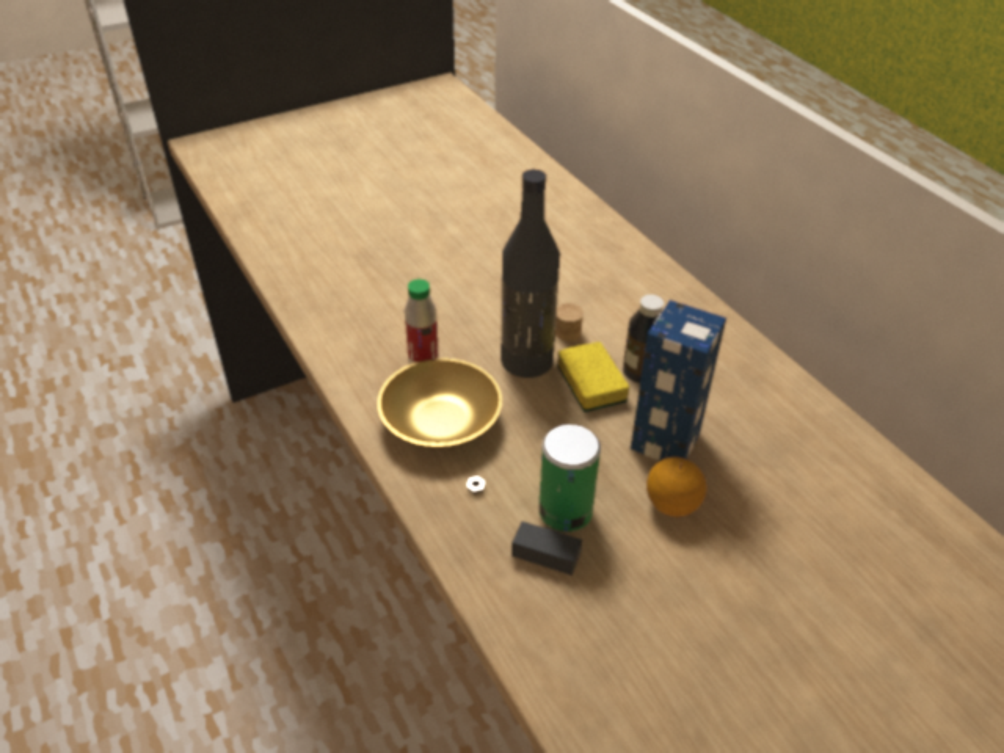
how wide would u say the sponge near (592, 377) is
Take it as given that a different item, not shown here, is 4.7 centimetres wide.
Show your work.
Distance from the camera: about 124.7 cm
Opposite edges: (571, 388), (614, 364)
Apparent span = sqrt((614 - 571)^2 + (388 - 364)^2) = 49 px
Focal length: about 910 px
Real span = distance from the camera * apparent span / focal length = 124.7 * 49 / 910 = 6.7 cm
